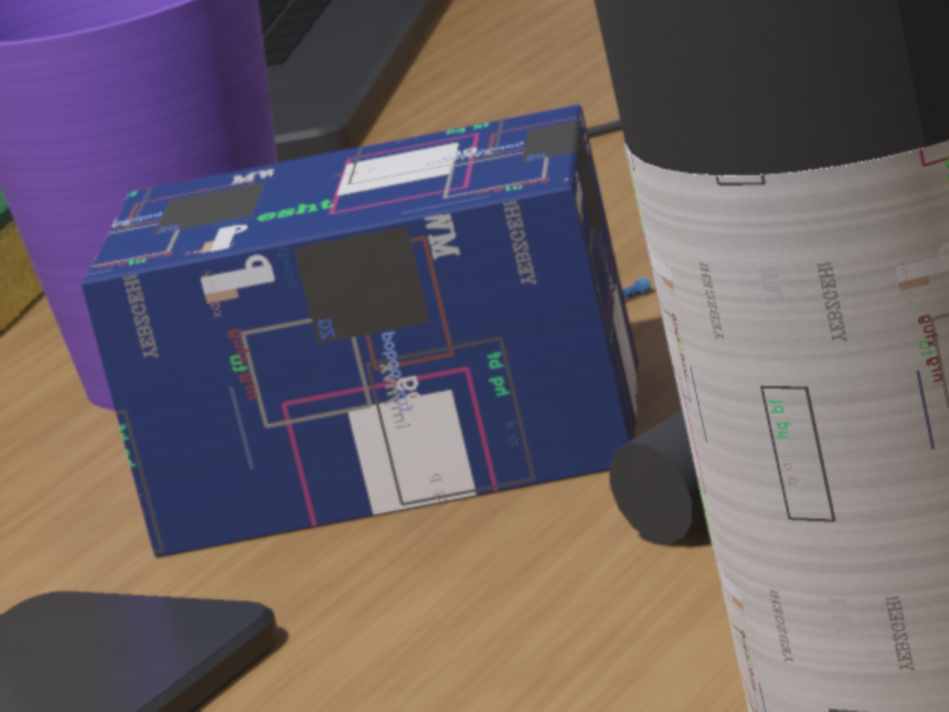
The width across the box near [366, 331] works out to 13 cm.
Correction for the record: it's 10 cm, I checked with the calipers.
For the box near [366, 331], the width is 10 cm.
